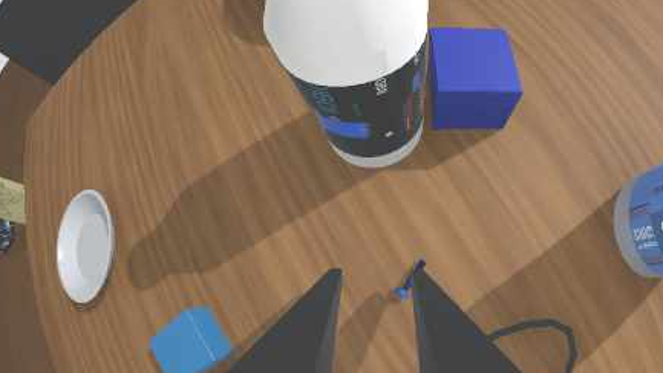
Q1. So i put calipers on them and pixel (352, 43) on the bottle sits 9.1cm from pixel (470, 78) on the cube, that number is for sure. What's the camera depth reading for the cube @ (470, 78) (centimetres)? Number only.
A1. 16

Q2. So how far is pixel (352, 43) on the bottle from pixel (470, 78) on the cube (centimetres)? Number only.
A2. 9.1

